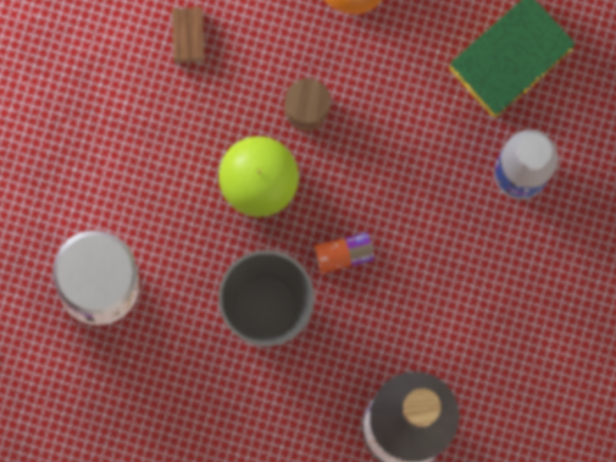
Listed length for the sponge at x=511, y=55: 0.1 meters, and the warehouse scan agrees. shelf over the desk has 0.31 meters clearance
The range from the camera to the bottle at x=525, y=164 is 3.4 meters.
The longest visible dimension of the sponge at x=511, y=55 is 0.1 meters.
